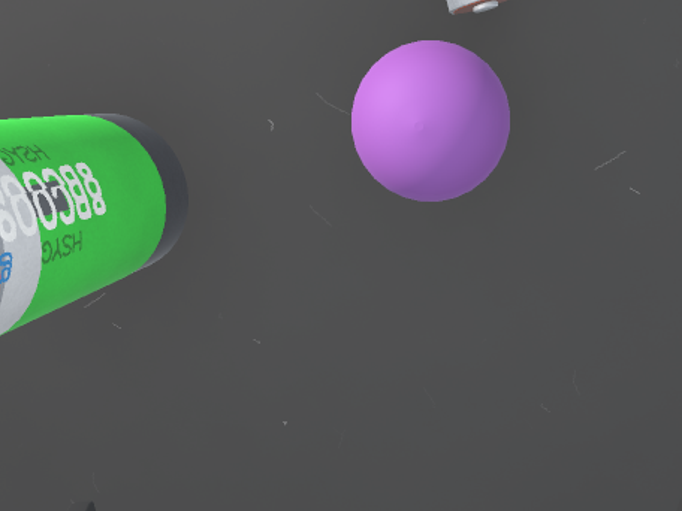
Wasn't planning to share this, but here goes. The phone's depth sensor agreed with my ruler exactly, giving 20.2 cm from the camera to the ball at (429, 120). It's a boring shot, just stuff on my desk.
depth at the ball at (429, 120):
20.2 cm.
